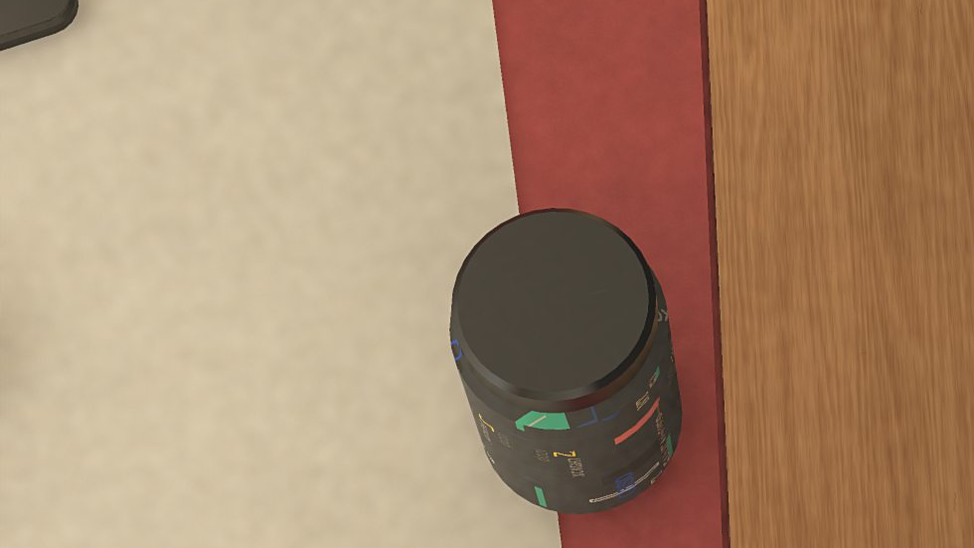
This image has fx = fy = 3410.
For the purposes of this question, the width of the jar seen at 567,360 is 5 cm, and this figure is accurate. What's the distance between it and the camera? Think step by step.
Physical span ~ 5.0 cm (your figure)
Edge pixels: (465, 391), (669, 330)
Span in pixels = sqrt((669 - 465)**2 + (391 - 330)**2) = 213 px
Distance from the camera = focal length * physical span / span in pixels = 3410 * 5.0 / 213 = 80.0 cm
